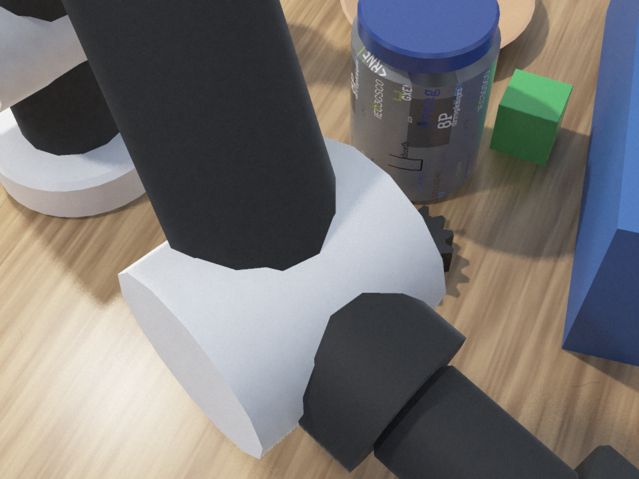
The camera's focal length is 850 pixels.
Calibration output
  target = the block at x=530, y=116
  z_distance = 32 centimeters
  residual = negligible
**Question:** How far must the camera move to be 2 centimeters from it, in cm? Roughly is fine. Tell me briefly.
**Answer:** That comes to 30 centimeters.

